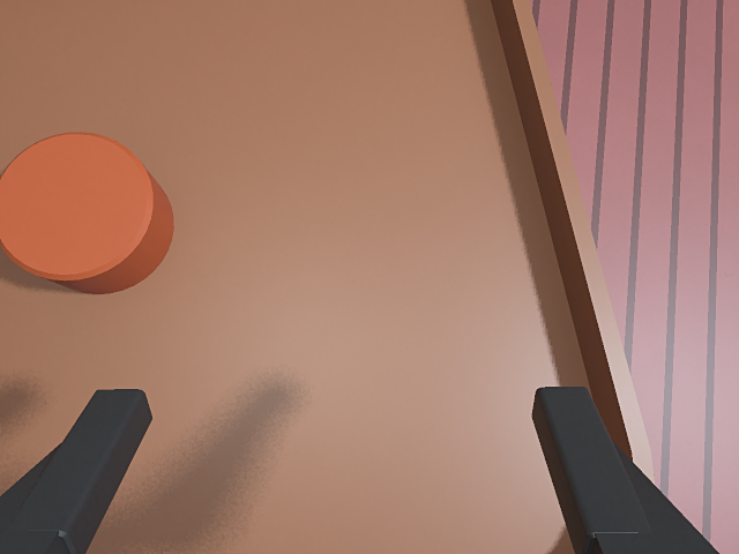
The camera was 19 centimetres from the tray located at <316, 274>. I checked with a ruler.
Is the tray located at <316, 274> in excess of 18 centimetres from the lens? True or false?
True.
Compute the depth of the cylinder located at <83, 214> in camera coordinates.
16 centimetres.
